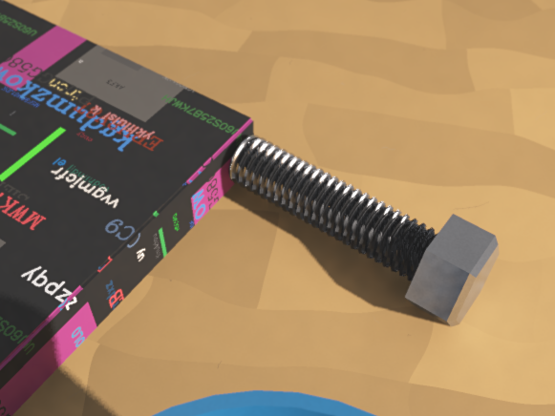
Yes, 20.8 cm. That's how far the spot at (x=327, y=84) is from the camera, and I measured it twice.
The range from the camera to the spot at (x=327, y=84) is 20.8 cm.
